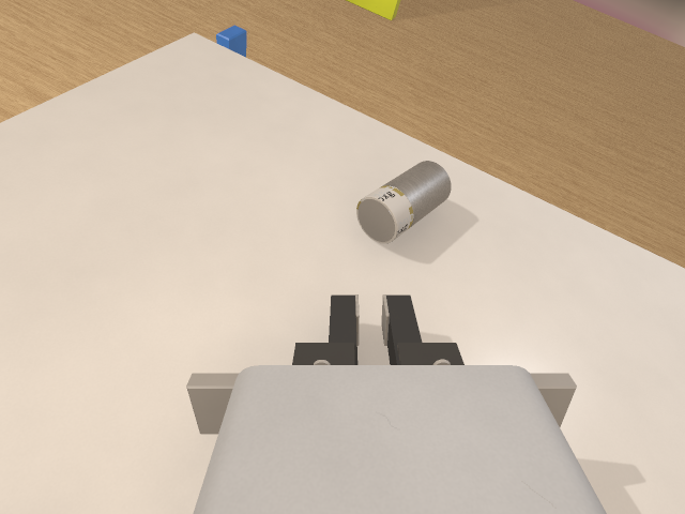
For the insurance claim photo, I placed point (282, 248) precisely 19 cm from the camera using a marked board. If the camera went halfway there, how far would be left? That would be 9.5 cm.
